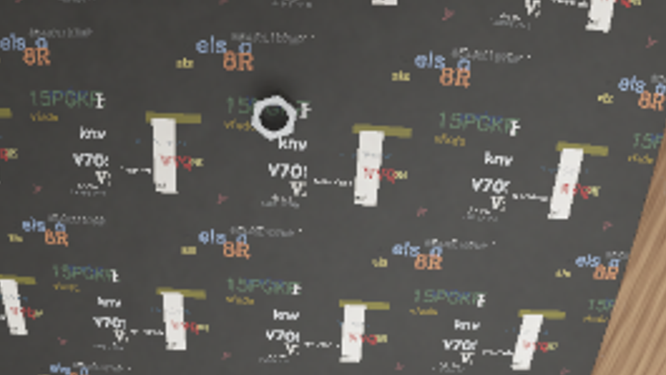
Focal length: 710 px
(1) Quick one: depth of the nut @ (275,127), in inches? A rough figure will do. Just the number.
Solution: 7
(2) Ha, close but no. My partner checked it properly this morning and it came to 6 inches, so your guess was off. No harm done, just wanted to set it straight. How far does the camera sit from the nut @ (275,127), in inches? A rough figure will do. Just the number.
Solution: 6
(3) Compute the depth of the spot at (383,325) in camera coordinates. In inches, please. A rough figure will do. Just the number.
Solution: 7
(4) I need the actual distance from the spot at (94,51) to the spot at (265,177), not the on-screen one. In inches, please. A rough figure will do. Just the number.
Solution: 2
